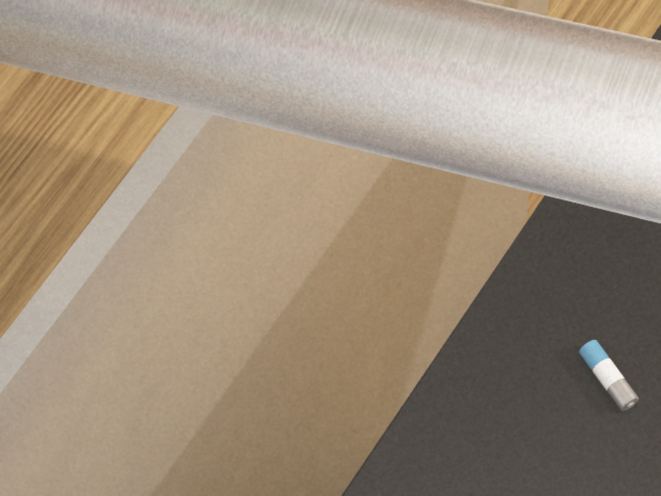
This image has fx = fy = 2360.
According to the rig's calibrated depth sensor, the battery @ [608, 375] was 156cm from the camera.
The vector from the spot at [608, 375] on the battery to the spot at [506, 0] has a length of 40cm.
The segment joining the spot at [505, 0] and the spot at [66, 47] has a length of 87cm.
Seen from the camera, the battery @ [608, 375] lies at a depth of 156cm.
